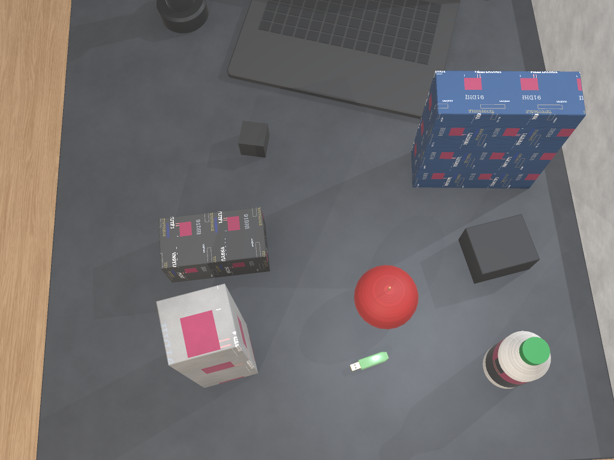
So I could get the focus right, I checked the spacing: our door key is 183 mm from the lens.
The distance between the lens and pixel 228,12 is 1029 mm.
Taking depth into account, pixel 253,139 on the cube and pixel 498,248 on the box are 362 mm apart.
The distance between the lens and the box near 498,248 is 842 mm.
